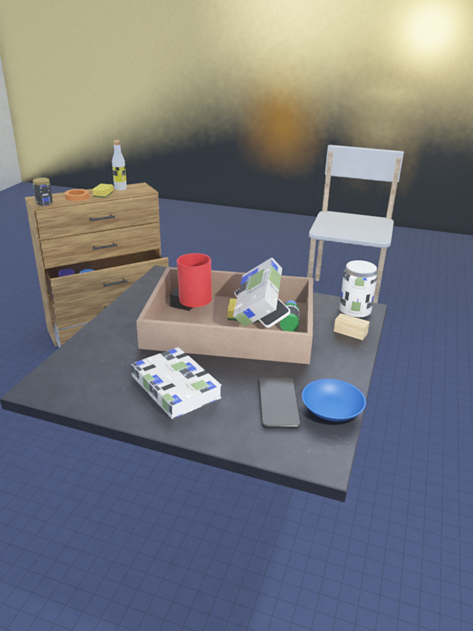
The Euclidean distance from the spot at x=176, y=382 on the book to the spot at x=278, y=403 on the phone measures 0.21 m.
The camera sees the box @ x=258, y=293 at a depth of 1.27 m.
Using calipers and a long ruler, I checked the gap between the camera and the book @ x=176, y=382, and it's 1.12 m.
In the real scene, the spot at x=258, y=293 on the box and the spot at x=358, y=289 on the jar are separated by 0.28 m, point to point.
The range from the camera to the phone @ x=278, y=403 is 1.11 m.
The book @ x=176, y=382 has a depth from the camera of 1.12 m.
